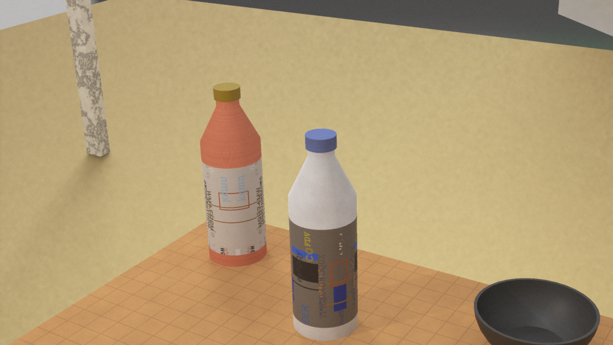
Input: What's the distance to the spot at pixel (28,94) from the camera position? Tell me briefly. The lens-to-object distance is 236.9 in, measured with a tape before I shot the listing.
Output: 236.9 in, going by the figure you gave.
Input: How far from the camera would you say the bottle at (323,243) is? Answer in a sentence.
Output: The camera is 43.3 in from the bottle at (323,243).
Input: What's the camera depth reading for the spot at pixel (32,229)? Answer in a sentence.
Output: It's 161 in away.
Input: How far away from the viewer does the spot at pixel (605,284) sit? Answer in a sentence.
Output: The camera is 137.1 in from the spot at pixel (605,284).
